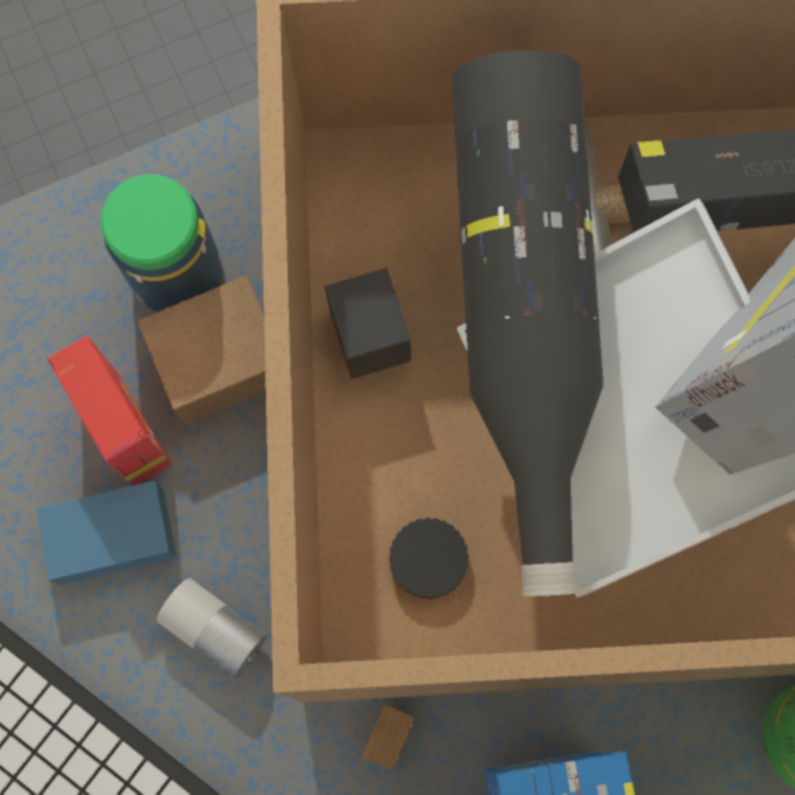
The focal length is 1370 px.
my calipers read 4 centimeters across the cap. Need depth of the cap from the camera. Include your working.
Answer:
True size ≈ 4.0 cm (given)
Opposite edges: (392, 546), (466, 570)
Size in the image = √((466 - 392)² + (570 - 546)²) = 78 px
Depth = focal length · true size / size in the image = 1370 · 4.0 / 78 = 70.3 cm
